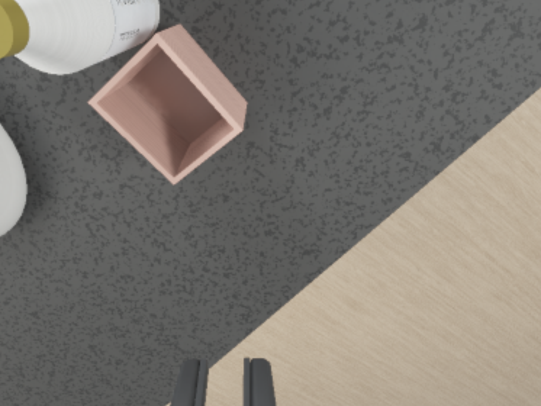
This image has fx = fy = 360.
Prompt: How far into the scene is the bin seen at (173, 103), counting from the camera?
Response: about 35 cm

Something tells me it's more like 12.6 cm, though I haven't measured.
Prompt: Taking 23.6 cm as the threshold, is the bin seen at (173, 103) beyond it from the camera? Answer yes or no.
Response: yes

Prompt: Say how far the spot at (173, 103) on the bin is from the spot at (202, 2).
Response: about 9.7 cm

